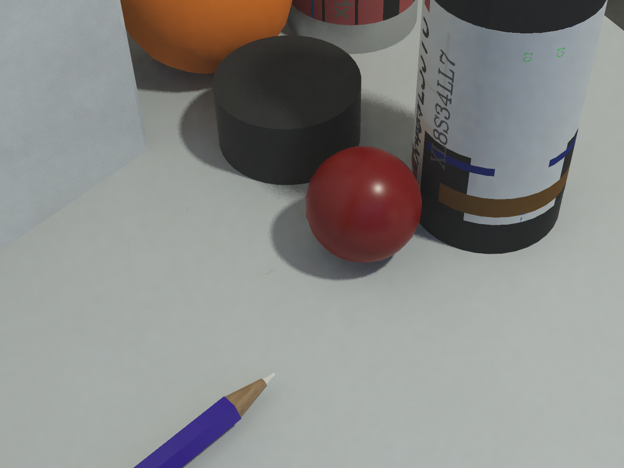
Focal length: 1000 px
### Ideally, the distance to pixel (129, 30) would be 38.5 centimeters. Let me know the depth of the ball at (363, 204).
Somewhere near 32.3 centimeters.

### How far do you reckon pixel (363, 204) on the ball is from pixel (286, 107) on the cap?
Roughly 6.2 centimeters.

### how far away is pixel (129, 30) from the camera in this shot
Looks like 40.5 centimeters.

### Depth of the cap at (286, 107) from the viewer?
36.7 centimeters or so.

